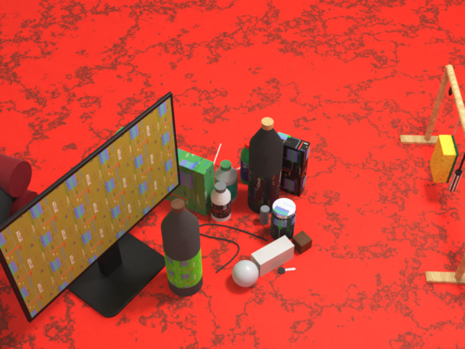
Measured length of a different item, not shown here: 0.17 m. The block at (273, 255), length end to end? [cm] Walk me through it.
Depth ≈ 164.1 cm
Endpoints: (256, 265), (293, 244)
Size in the image = sqrt((293 - 256)^2 + (265 - 244)^2) = 43 px
Focal length ≈ 650 px
Real size = depth * size in the image / focal length = 164.1 * 43 / 650 = 10.9 cm
